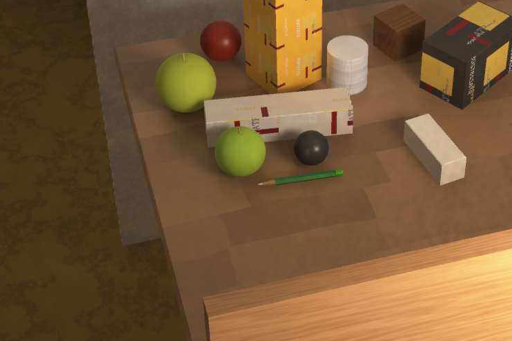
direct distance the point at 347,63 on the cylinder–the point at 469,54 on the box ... 0.16 m
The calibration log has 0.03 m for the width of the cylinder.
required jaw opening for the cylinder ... 0.03 m
